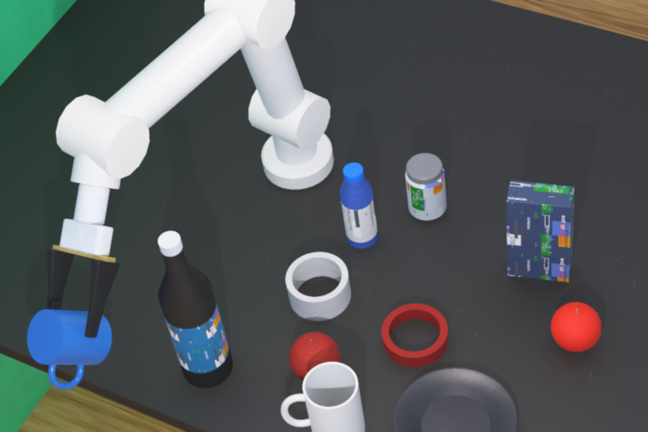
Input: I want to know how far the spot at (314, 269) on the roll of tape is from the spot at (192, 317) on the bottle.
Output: That's roughly 29cm.
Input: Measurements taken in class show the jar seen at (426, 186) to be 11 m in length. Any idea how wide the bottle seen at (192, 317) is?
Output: My estimate is 7cm.
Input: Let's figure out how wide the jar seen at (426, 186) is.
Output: Around 6cm across.
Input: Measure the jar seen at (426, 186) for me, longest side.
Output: It looks closer to 11cm, so I'd double-check that 11 m.
